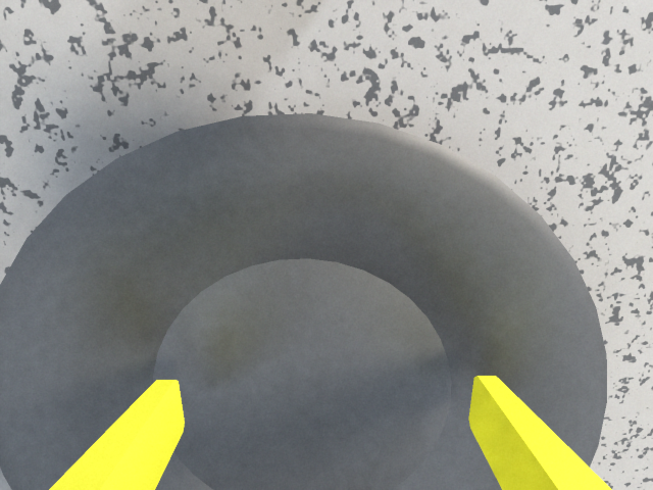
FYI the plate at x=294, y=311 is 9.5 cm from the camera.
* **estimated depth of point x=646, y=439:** 11.3 cm
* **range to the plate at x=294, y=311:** 9.5 cm
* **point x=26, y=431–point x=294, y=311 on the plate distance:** 7.8 cm
